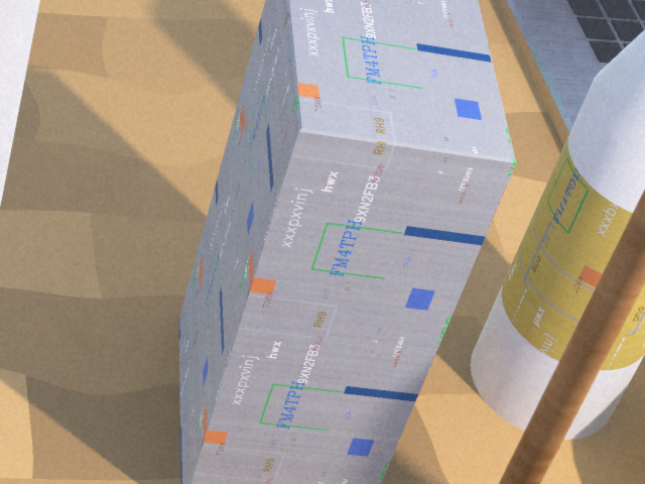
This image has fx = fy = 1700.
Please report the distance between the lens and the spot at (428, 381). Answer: 66.1 centimetres.
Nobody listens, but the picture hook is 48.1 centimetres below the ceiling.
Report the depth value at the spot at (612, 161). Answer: 57.3 centimetres.
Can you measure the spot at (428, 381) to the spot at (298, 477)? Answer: 10.3 centimetres.
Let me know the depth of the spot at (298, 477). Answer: 57.4 centimetres.
